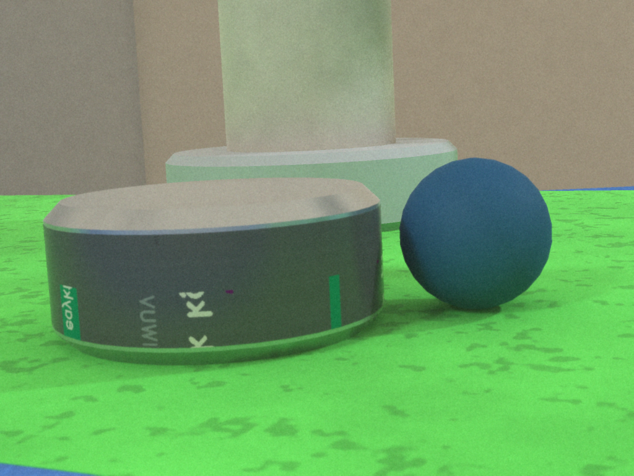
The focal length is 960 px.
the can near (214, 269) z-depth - 0.21 m
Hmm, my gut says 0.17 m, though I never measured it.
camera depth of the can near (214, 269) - 0.21 m
